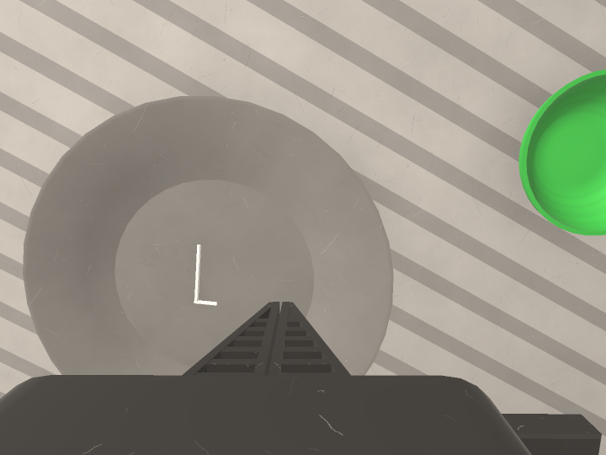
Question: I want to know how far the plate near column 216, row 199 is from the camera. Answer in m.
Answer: About 0.294 metres.

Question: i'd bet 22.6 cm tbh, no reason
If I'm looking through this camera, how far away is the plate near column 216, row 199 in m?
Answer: About 0.294 metres.

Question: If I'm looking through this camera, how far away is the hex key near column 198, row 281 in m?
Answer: About 0.304 metres.

